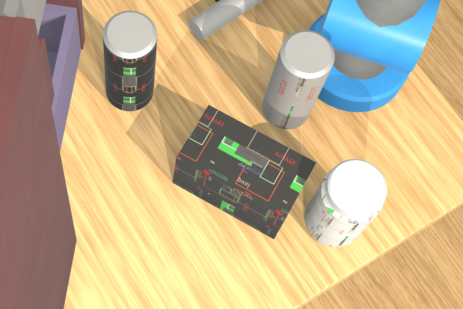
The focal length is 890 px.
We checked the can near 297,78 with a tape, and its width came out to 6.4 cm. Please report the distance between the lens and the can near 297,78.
It's 107.2 cm away.

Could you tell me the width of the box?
15.1 cm

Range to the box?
The camera is 109.2 cm from the box.

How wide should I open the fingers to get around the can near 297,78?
6.4 cm wide.

